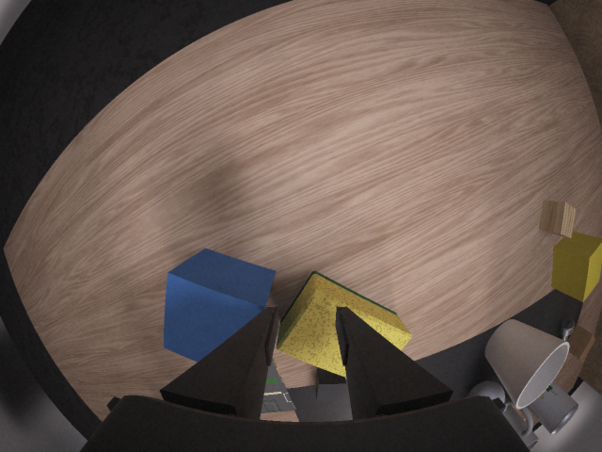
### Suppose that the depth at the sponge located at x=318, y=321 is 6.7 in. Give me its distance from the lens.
6.7 in.

